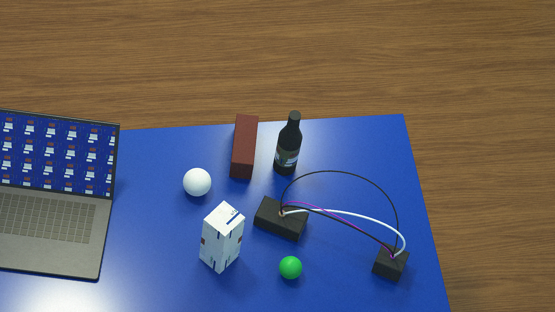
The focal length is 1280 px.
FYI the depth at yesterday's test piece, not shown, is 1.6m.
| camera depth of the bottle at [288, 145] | 3.18m. |
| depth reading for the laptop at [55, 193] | 3.18m. |
